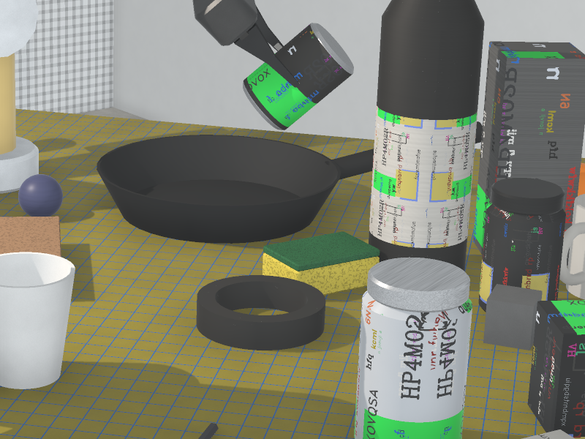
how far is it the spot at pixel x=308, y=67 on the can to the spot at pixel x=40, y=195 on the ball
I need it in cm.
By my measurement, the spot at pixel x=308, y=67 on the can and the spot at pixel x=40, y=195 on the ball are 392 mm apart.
39.2 centimetres

